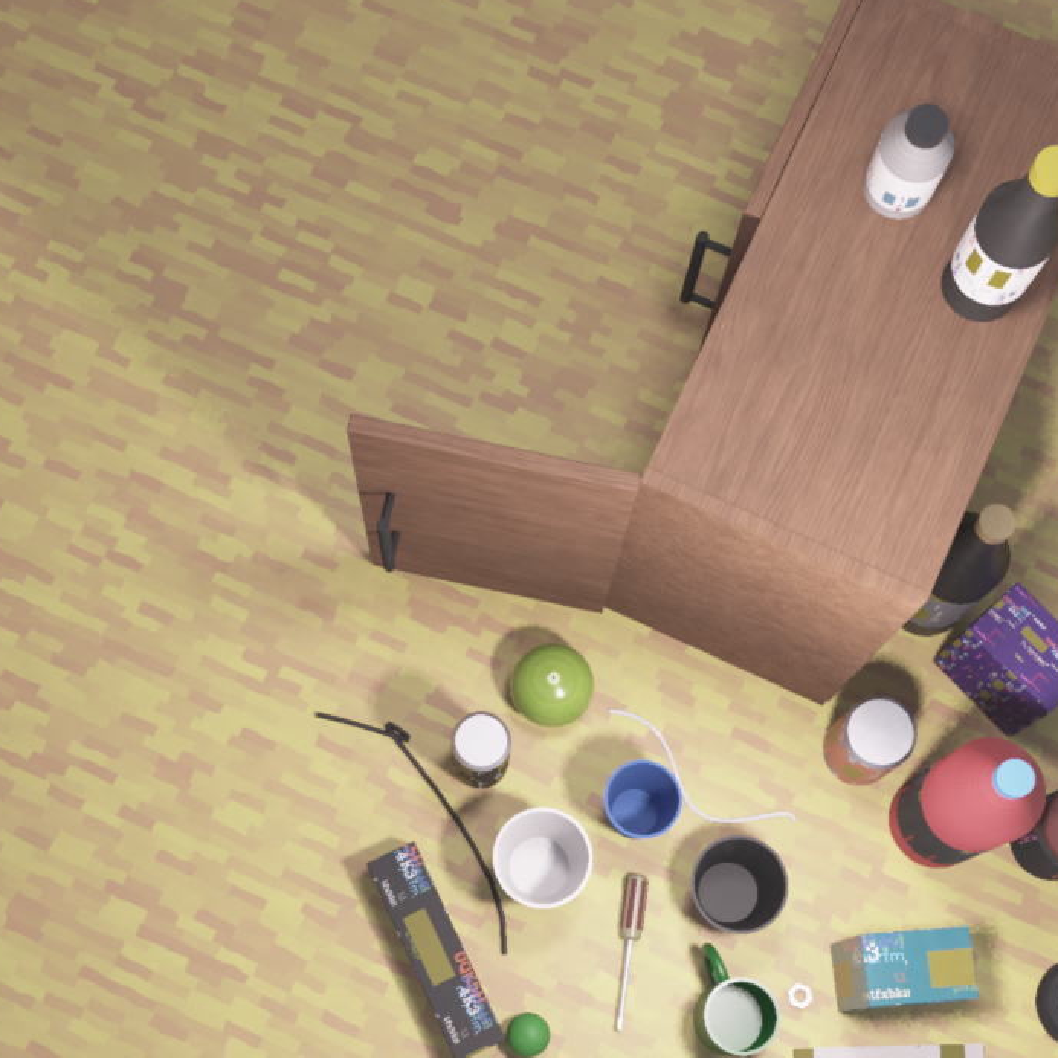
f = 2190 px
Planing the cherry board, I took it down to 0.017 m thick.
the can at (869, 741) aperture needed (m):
0.06
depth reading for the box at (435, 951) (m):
1.97
